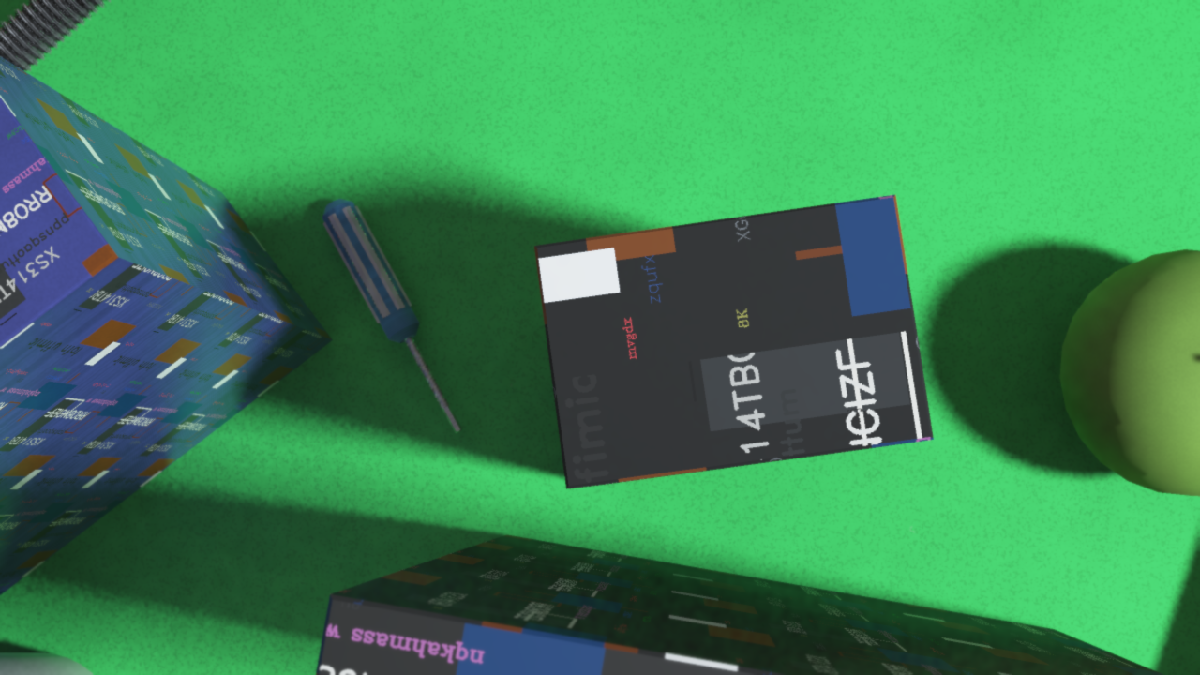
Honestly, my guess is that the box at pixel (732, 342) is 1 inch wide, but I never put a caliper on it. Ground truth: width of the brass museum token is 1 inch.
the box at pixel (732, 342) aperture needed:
2.5 inches
